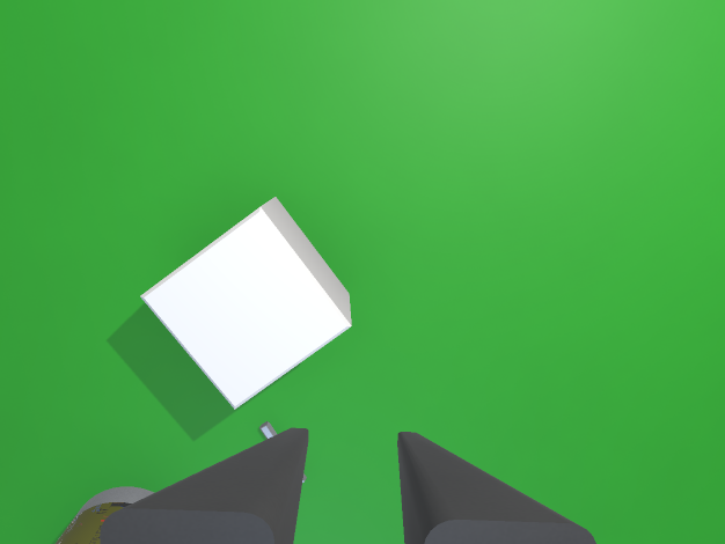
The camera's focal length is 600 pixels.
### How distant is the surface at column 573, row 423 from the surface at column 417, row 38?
220 mm

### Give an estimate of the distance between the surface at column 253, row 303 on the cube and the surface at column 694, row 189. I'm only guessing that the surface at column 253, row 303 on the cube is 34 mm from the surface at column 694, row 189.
231 mm

